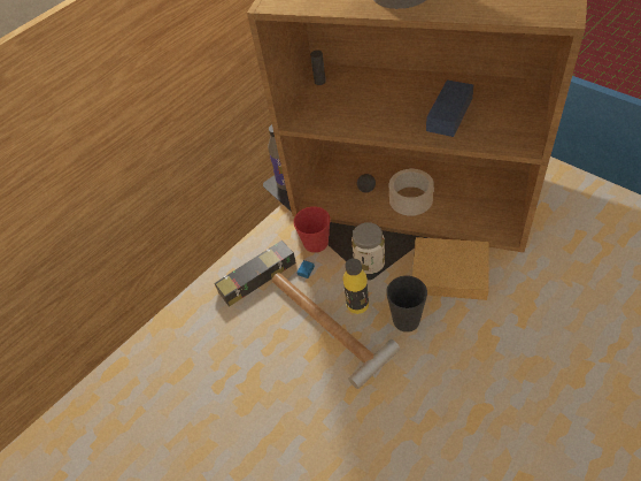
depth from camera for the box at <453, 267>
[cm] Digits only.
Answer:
115.8
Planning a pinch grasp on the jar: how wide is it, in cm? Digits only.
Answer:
6.1
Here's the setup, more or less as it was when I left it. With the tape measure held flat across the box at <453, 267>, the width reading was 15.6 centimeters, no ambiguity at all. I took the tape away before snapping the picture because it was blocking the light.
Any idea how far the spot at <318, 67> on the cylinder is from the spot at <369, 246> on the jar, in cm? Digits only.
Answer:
40.8
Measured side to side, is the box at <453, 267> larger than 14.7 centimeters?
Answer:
Yes.
